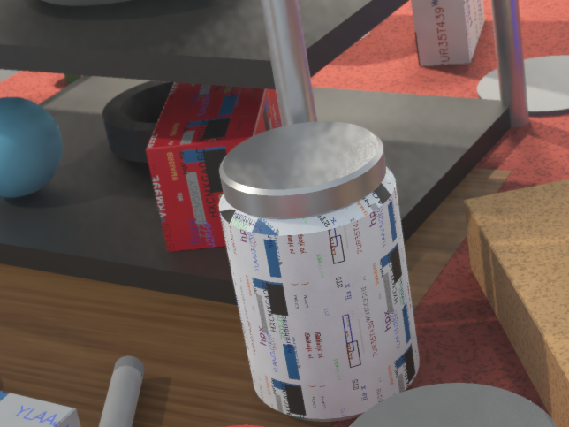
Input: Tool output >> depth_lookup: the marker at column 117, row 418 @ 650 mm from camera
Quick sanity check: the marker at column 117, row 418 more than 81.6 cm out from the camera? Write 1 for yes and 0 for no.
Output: 0
